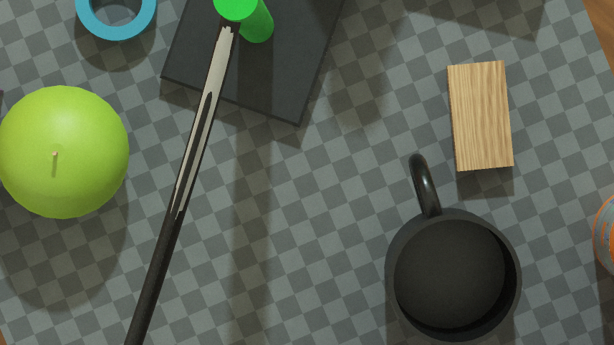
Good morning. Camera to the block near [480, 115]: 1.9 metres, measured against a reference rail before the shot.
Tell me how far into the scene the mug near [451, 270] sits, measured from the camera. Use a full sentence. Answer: The mug near [451, 270] is at a depth of 1.92 metres.
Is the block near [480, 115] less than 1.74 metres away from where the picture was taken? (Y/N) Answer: N.
